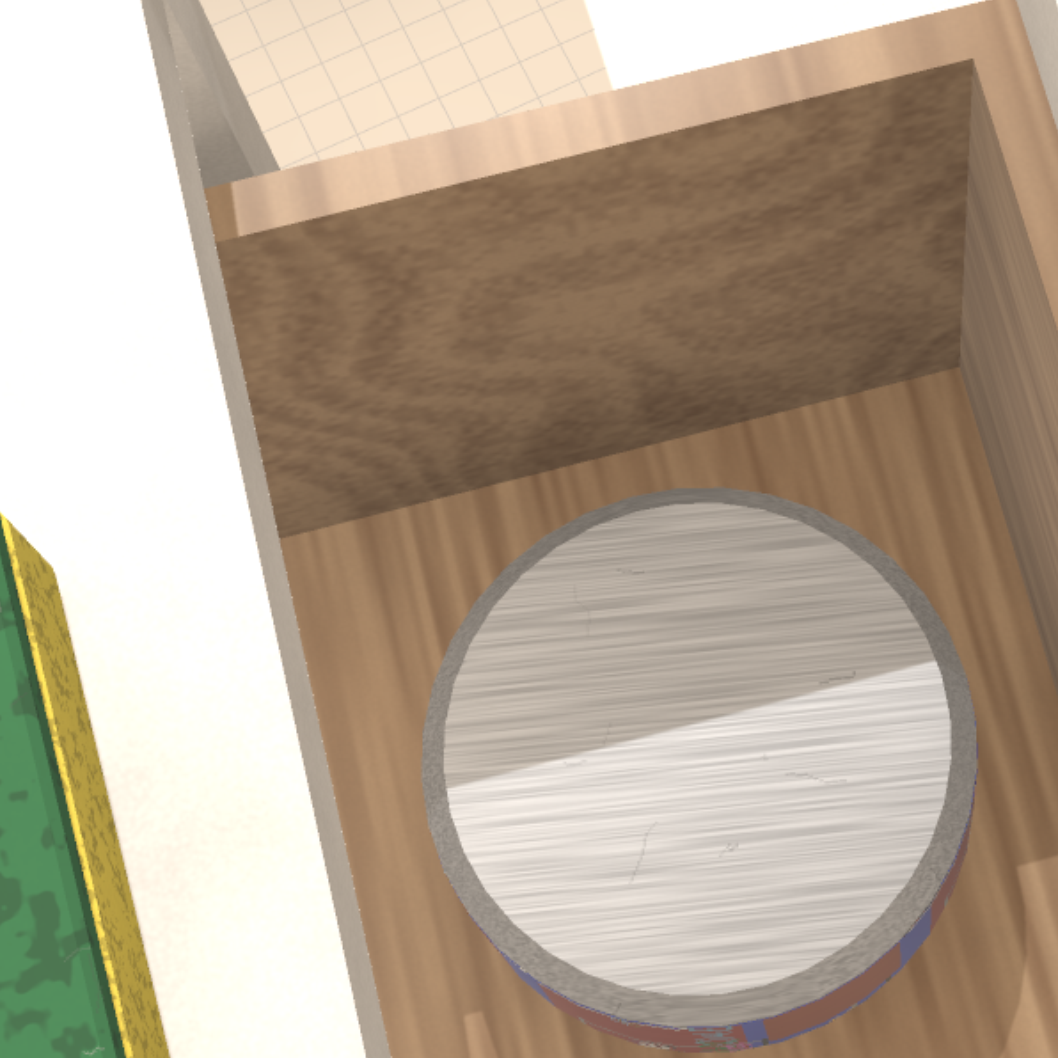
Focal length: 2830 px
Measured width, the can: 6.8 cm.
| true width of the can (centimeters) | 6.8 |
